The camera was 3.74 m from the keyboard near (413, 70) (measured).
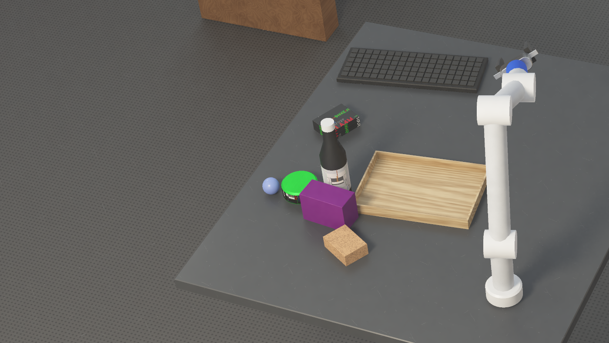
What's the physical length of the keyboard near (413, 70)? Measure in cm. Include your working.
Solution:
Distance = 374.0 cm (as stated)
Edge pixels: (342, 64), (482, 75)
Span in pixels = √((482 - 342)² + (75 - 64)²) = 140 px
Focal length ≈ 1680 px
Real span = distance · span in pixels / focal length = 374.0 · 140 / 1680 = 31.2 cm
